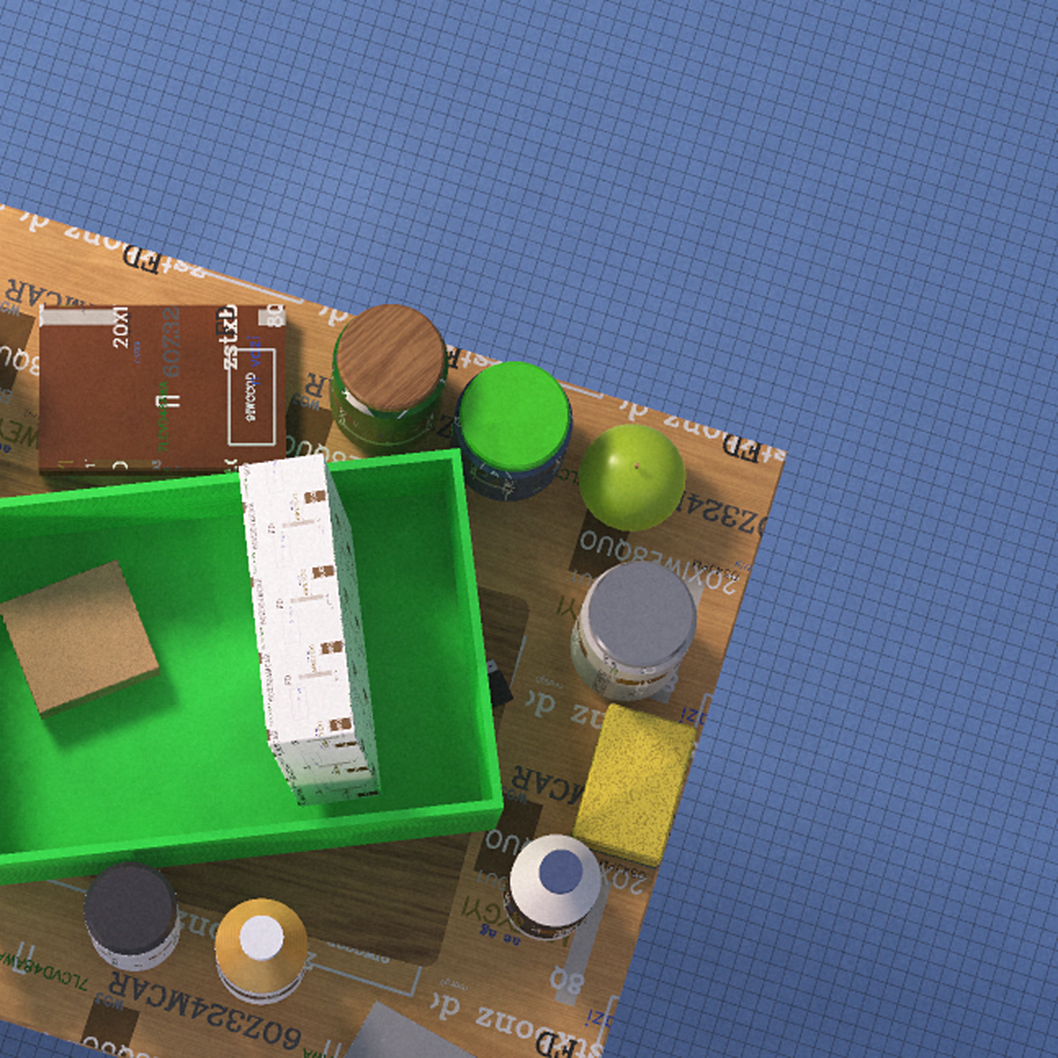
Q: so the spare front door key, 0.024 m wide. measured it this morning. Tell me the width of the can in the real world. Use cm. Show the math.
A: Distance ≈ 307.8 cm
Edges: (84, 916), (179, 916)
Size in the image = 179 - 84 = 95 px
Focal length ≈ 4400 px
Real size = distance × size in the image / focal length = 307.8 × 95 / 4400 = 6.6 cm
